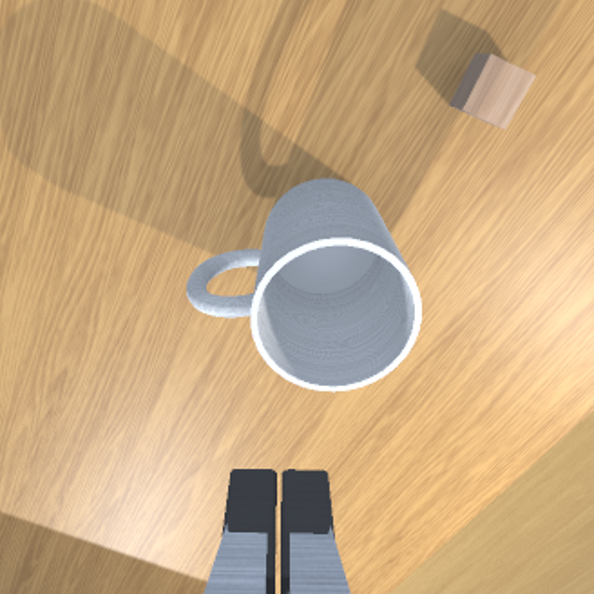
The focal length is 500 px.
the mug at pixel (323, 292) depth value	0.326 meters
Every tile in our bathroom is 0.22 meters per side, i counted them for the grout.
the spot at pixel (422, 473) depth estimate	0.396 meters
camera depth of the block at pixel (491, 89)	0.261 meters
